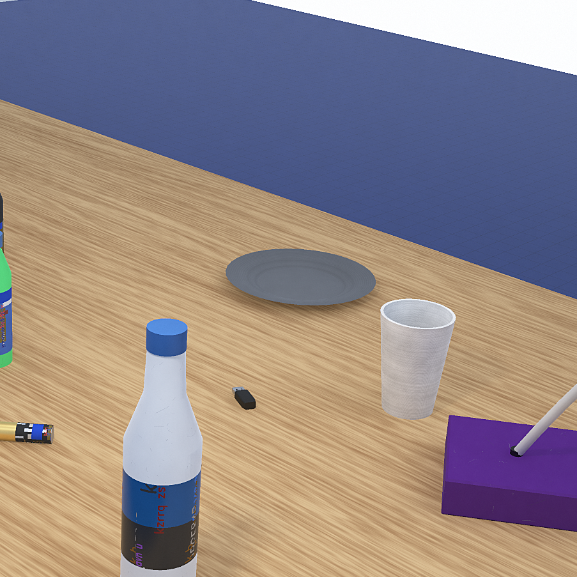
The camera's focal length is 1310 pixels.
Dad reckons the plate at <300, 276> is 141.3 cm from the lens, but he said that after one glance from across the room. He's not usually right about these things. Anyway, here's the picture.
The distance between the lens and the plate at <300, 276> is 168 cm.
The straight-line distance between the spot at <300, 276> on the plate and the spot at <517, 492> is 58.5 cm.
